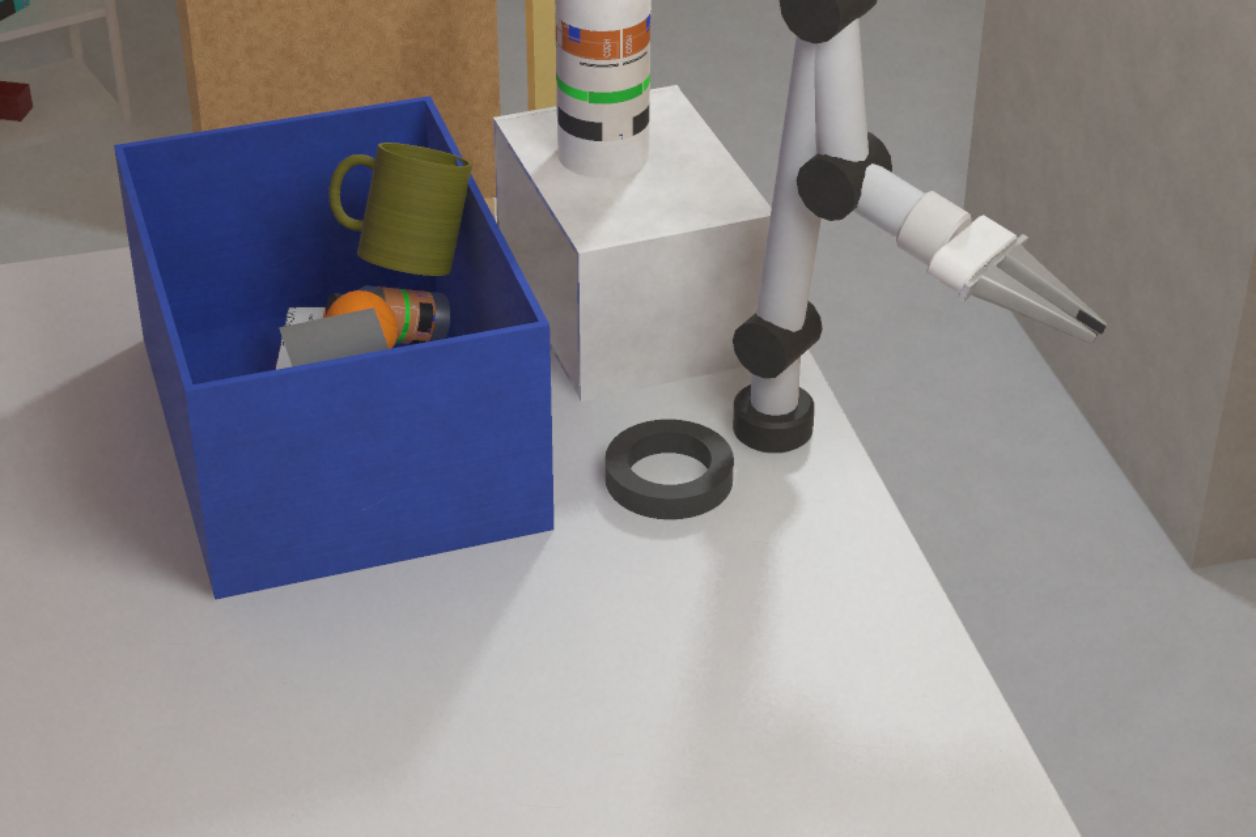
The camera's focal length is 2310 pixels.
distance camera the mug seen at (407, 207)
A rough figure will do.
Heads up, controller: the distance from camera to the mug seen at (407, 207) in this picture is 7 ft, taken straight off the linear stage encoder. Based on your figure, 7 ft.
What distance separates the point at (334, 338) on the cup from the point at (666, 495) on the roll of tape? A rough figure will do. It comes to 1 ft.
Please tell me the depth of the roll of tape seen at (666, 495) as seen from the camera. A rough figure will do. The camera is 7 ft from the roll of tape seen at (666, 495).
